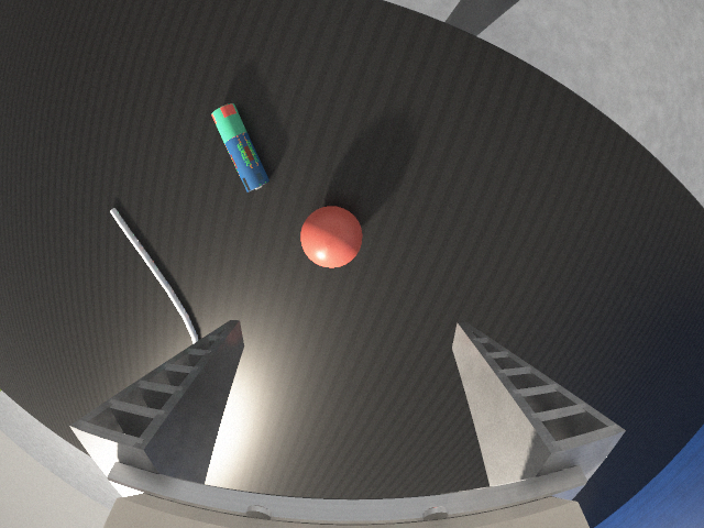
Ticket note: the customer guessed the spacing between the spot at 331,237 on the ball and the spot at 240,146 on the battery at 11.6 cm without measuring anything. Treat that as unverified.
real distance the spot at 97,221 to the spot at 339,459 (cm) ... 37.6
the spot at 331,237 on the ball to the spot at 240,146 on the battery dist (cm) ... 9.1
